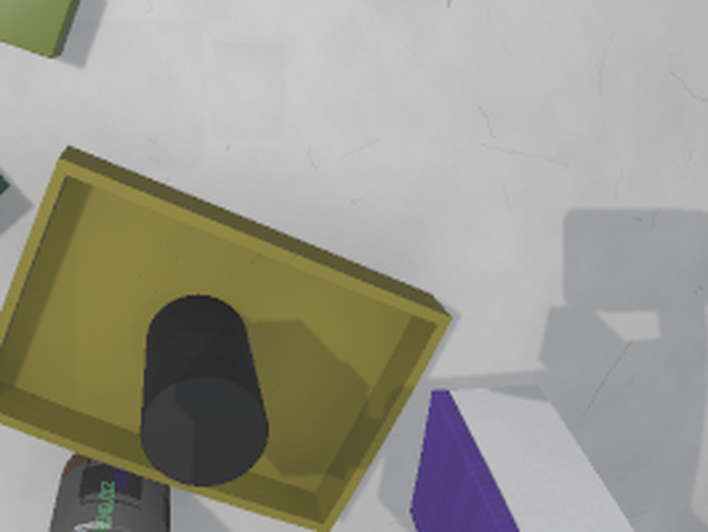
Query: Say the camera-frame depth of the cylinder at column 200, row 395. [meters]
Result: 0.254
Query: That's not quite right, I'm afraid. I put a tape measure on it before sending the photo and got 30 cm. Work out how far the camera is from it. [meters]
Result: 0.3
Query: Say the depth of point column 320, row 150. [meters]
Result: 0.381
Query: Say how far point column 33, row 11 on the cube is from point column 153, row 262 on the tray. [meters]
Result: 0.135
